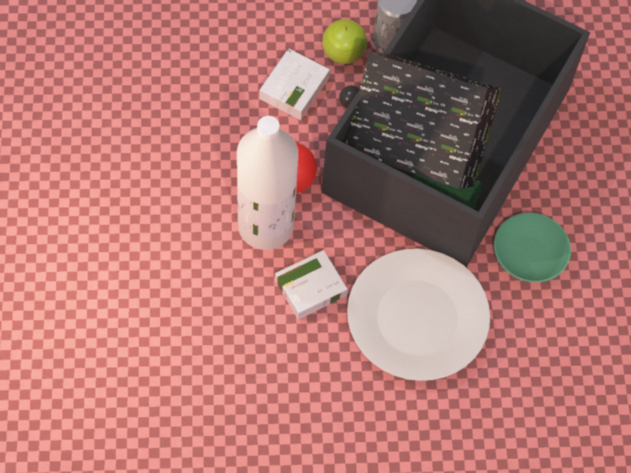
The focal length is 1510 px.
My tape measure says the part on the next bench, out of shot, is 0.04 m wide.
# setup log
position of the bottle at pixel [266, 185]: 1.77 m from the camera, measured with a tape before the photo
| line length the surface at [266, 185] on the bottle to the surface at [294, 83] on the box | 0.28 m |
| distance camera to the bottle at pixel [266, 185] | 1.77 m |
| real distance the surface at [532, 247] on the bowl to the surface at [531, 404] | 0.21 m |
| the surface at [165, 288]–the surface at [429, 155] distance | 0.37 m |
